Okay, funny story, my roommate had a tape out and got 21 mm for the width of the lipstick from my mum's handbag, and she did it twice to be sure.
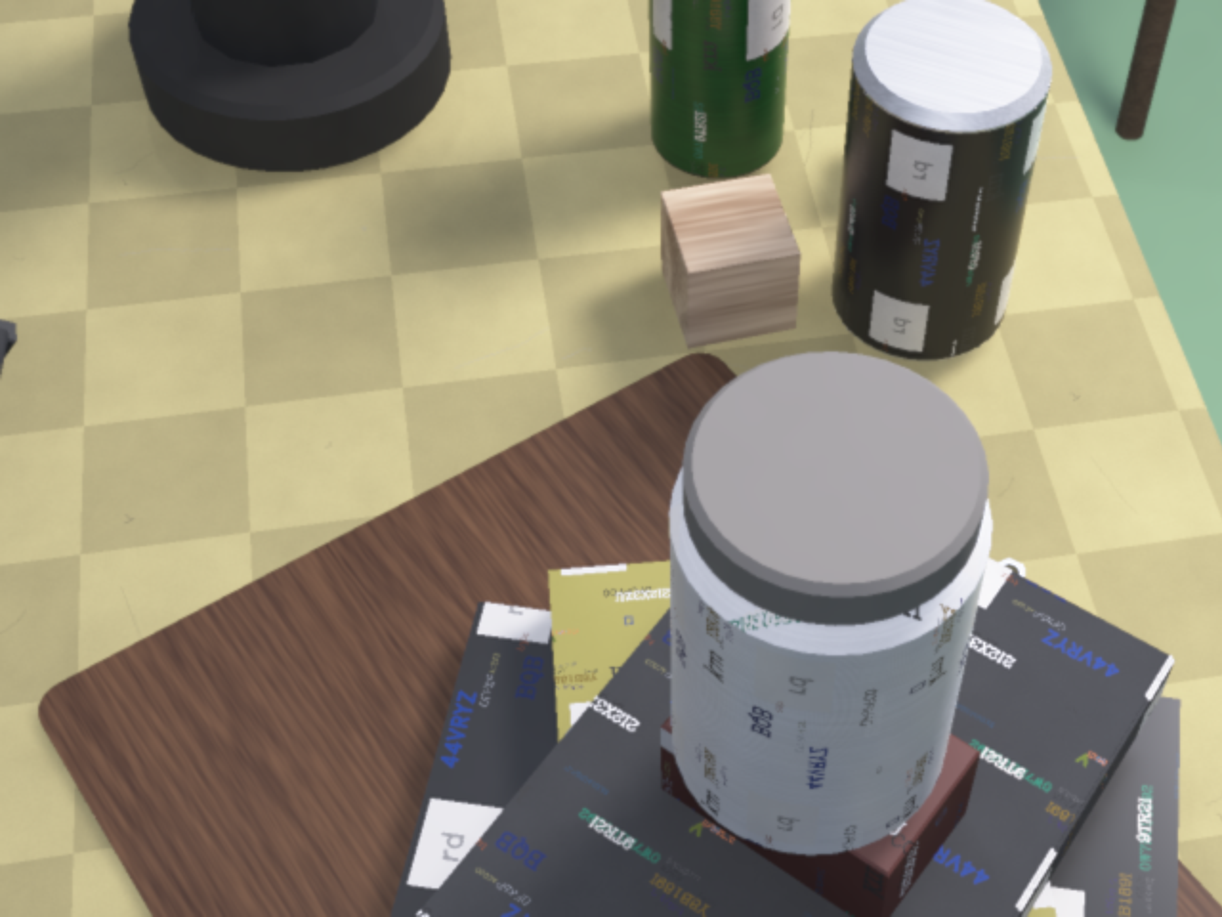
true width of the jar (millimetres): 68
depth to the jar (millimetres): 401
